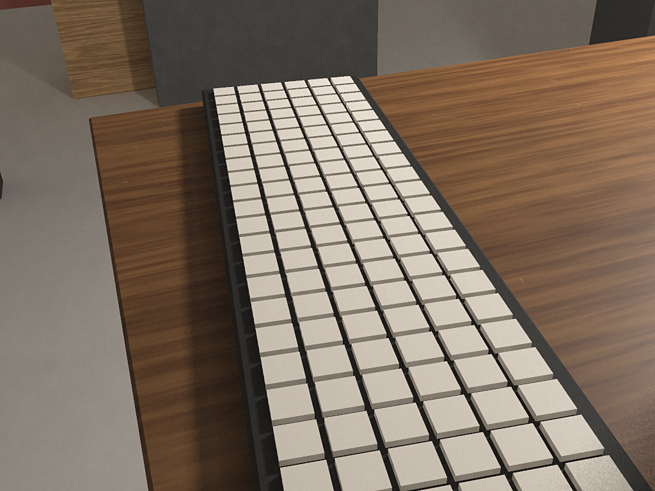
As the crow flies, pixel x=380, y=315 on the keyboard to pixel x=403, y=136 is 22.7 centimeters.
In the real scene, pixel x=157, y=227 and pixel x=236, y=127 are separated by 11.2 centimeters, point to point.
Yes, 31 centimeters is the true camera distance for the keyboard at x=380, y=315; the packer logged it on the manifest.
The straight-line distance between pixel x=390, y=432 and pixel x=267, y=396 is 5.1 centimeters.
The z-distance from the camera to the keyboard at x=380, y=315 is 31 centimeters.
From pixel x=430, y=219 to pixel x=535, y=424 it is 14.4 centimeters.
